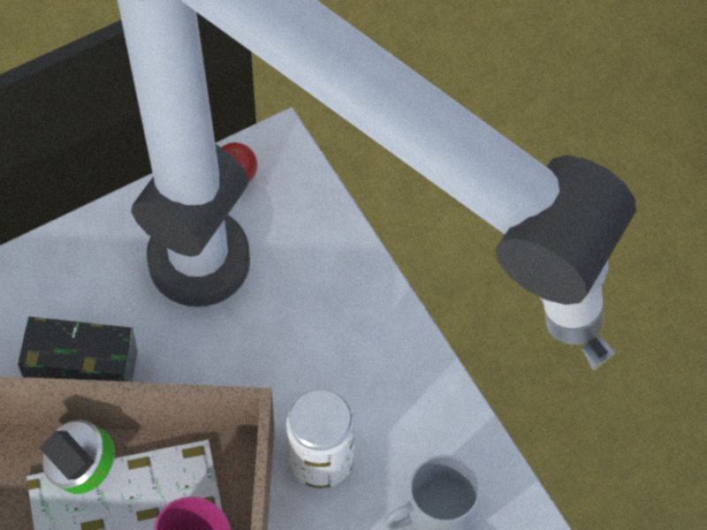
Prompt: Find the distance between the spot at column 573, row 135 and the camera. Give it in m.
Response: 3.57m.

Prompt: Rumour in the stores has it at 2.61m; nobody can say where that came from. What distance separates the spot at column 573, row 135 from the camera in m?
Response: 3.57m.

